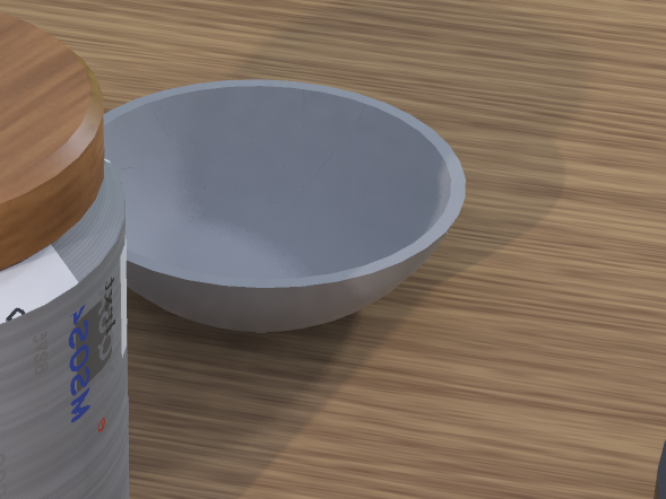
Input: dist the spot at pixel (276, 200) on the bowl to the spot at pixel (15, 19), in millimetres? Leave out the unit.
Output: 138
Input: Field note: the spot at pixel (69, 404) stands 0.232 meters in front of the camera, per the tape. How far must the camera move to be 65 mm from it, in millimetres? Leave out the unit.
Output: 167
